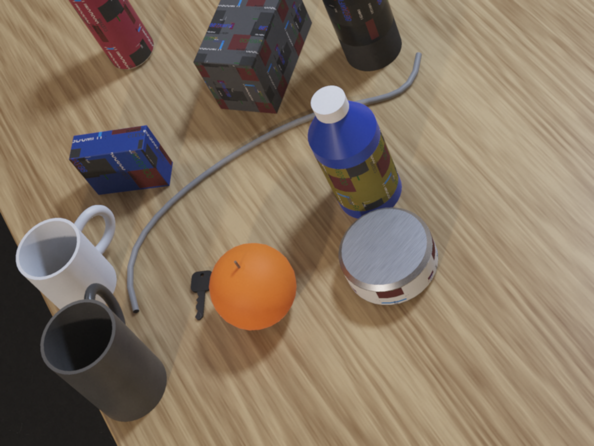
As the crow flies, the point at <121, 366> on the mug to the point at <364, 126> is 11.5 in.
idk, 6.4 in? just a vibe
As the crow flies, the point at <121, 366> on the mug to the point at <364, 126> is 11.5 in.
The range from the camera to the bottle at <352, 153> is 36.7 in.
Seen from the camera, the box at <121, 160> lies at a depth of 42.3 in.
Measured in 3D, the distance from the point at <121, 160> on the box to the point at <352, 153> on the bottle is 10.4 in.
